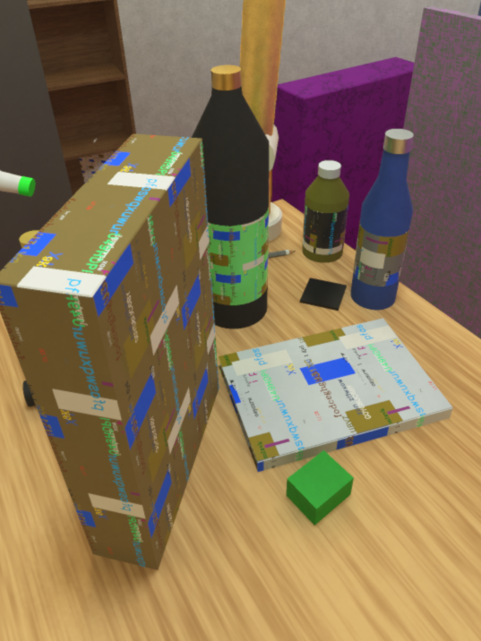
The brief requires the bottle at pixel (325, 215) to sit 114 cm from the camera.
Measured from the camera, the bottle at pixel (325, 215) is 74 cm away.
